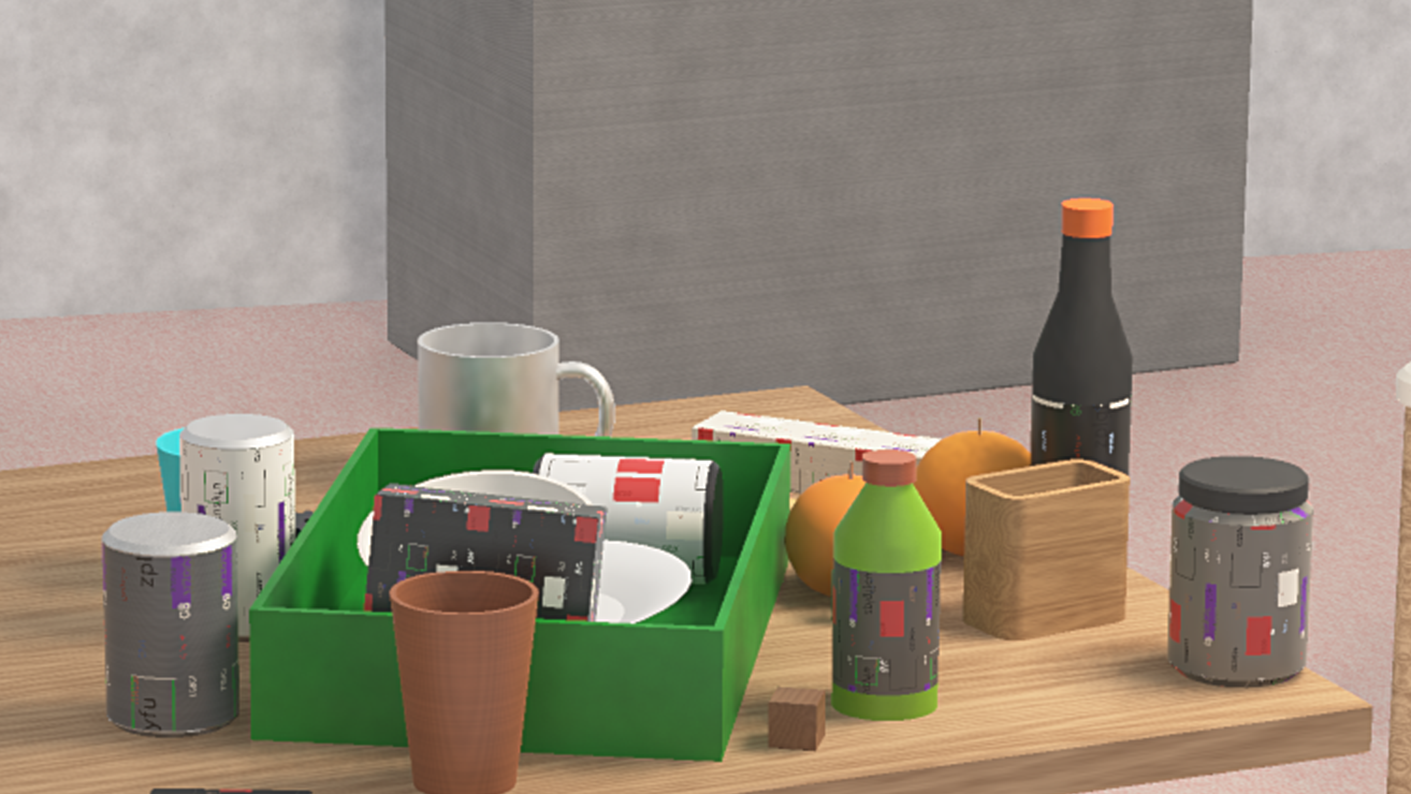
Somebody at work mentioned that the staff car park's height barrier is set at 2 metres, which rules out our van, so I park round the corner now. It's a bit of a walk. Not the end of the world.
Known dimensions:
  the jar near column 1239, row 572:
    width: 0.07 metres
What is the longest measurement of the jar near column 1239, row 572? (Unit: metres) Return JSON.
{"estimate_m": 0.12}
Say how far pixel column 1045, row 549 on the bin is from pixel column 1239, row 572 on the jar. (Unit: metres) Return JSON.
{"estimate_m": 0.13}
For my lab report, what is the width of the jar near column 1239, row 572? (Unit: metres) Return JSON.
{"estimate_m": 0.07}
